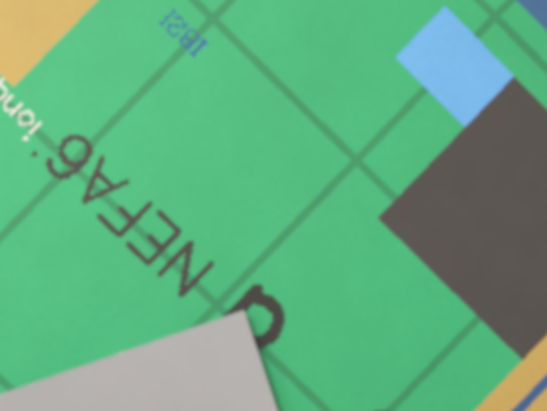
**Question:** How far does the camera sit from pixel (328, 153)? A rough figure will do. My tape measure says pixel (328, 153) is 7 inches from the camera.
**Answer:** 7 inches

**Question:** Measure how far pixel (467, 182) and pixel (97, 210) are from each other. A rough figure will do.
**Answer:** 3 inches

